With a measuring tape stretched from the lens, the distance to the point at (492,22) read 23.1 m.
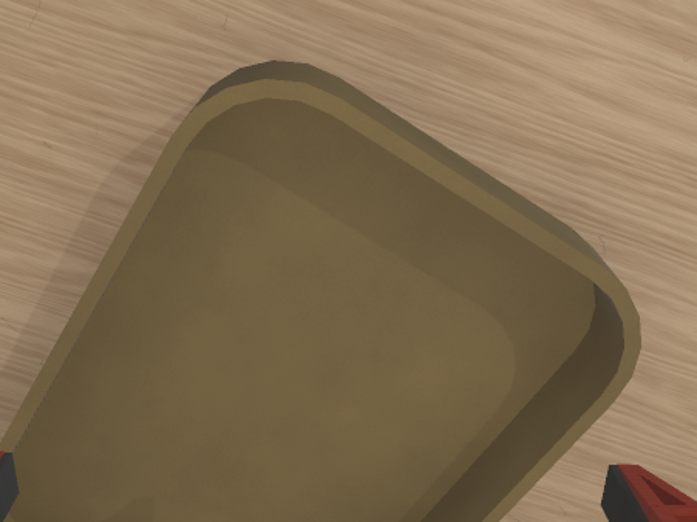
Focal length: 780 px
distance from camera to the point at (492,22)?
That 23.1 m doesn't fit this picture. I'd estimate 23.1 cm.

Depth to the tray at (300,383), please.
27.4 cm

